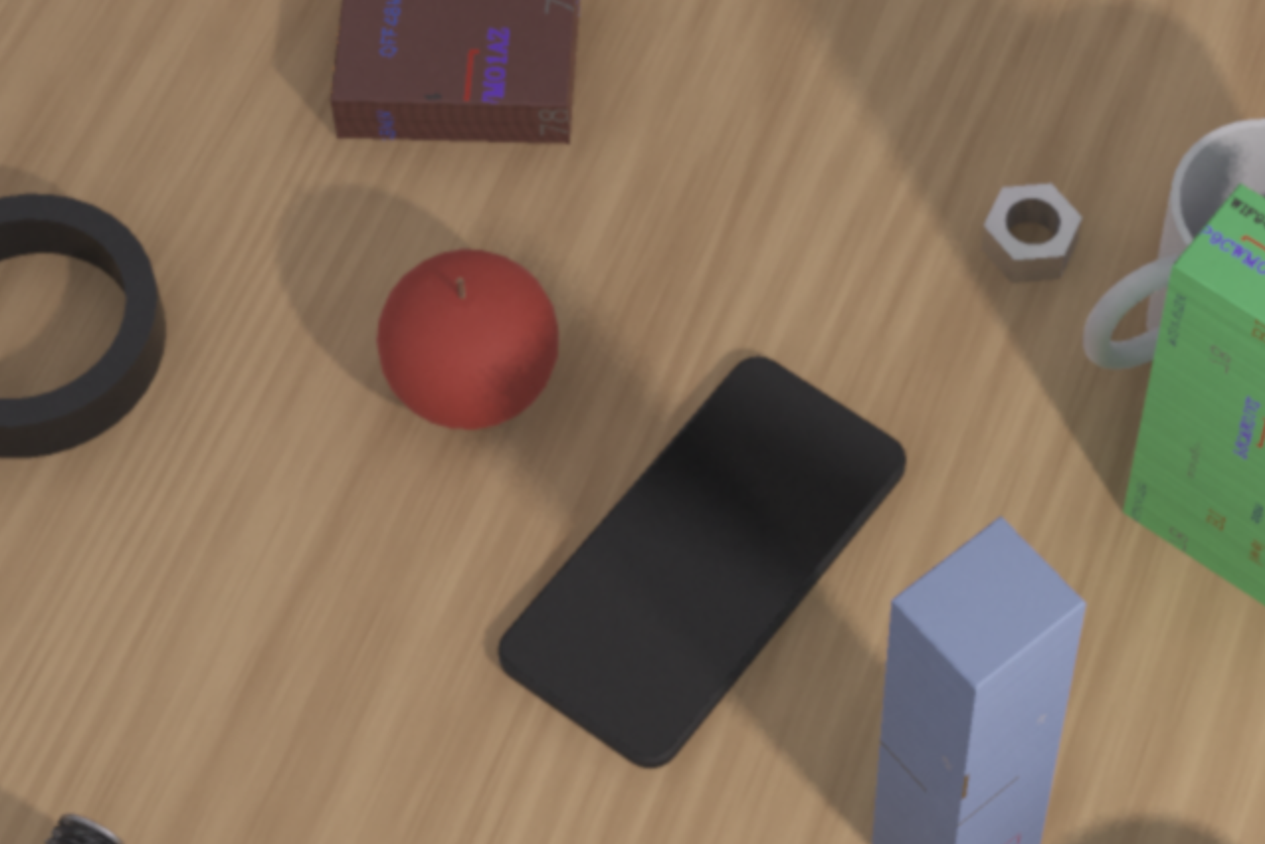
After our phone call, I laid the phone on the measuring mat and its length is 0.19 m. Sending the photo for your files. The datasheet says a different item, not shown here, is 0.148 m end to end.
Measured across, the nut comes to 0.043 m.
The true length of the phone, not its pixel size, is 0.19 m.
